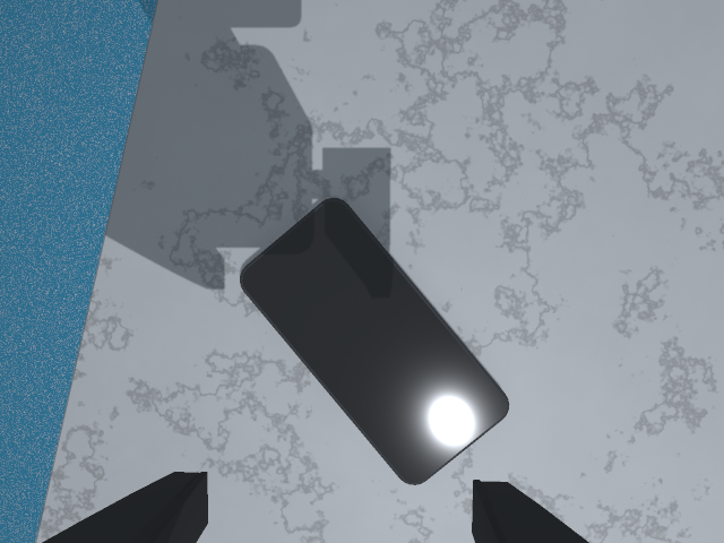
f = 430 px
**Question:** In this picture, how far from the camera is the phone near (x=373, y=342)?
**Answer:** 23.5 cm

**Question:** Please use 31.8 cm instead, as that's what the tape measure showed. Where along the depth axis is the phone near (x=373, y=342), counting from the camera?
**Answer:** 31.8 cm

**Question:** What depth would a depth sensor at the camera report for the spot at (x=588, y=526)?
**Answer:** 33 cm

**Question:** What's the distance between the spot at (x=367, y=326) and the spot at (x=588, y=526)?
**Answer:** 22.9 cm

